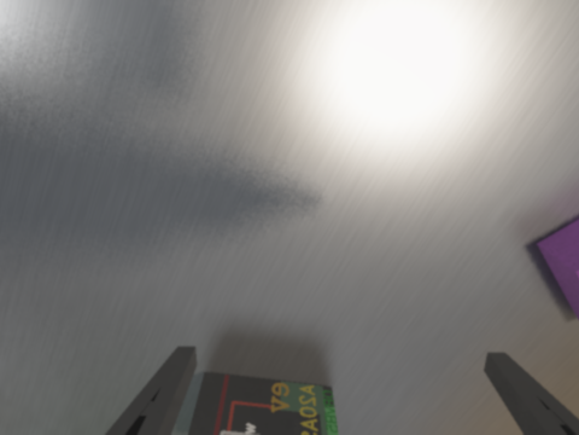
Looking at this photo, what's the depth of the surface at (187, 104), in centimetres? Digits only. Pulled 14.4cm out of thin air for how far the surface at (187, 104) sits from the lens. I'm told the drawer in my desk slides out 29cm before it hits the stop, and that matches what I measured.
18.4
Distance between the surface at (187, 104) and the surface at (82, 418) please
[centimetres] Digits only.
22.4
